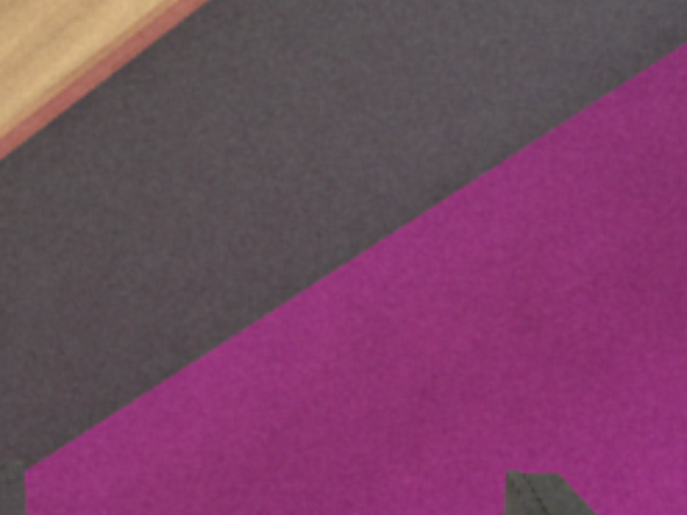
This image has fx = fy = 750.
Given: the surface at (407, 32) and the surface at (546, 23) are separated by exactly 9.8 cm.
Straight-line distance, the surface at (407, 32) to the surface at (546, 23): 9.8 cm.
